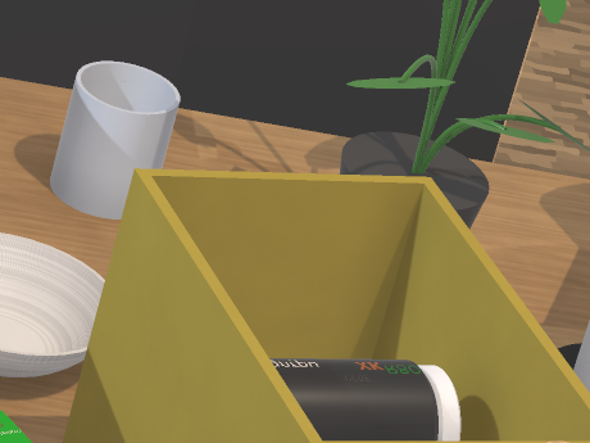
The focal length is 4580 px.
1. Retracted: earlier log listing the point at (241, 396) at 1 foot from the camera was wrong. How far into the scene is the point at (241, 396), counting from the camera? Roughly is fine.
~9 feet
